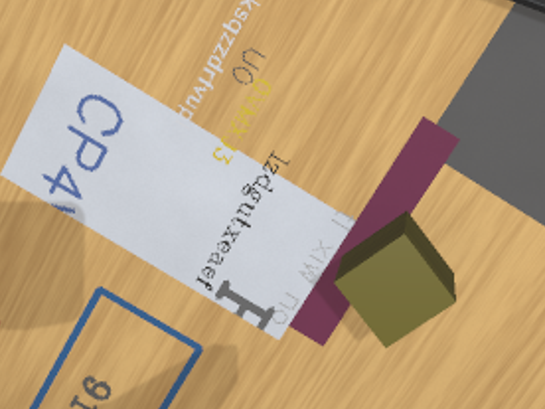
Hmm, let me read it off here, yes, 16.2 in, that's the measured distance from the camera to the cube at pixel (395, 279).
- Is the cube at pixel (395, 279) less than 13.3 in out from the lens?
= no
